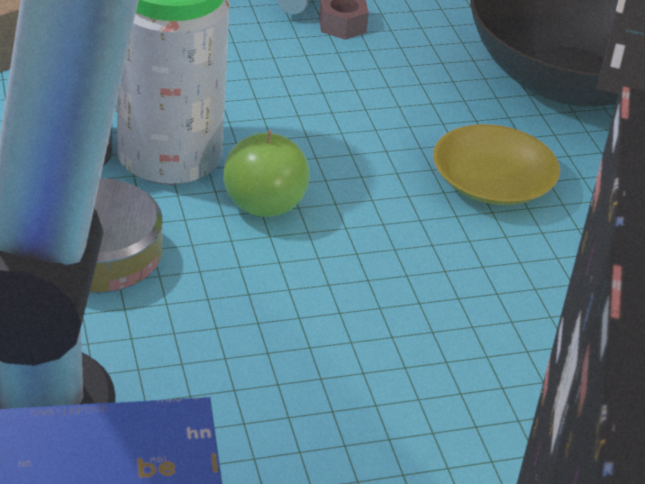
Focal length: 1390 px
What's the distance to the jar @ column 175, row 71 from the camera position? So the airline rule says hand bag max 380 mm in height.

922 mm

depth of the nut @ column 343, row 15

1148 mm

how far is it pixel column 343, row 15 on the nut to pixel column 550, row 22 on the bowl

179 mm

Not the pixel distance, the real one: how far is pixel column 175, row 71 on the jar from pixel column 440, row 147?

216 mm

